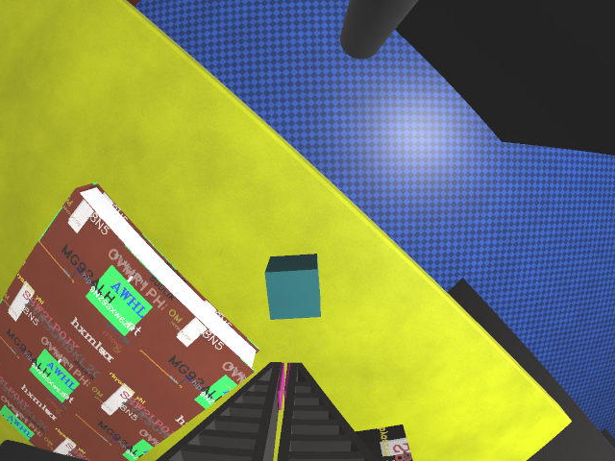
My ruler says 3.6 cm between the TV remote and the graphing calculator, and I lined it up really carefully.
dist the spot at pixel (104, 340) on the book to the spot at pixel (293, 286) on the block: 12.5 cm
